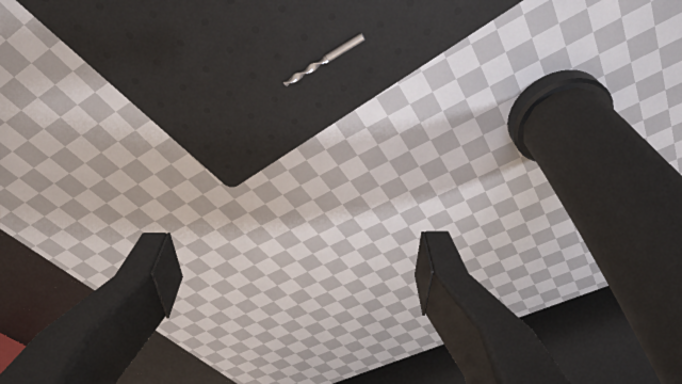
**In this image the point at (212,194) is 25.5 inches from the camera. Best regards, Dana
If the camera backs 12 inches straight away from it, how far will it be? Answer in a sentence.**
It works out to 37.5 inches.

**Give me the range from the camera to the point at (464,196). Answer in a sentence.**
That's 26.3 inches.

